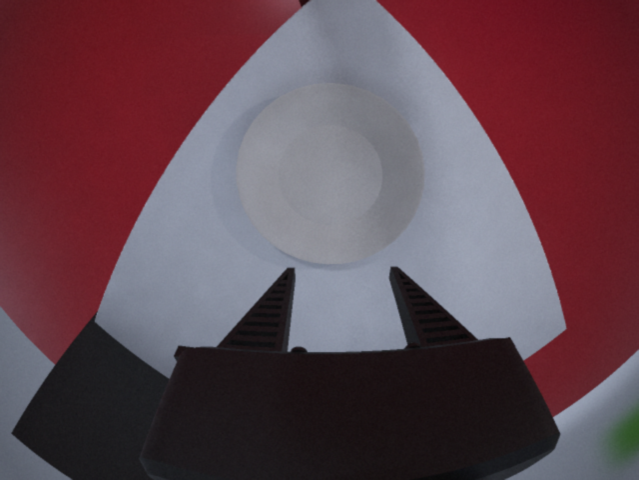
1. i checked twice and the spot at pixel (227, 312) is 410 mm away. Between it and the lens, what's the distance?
410 mm
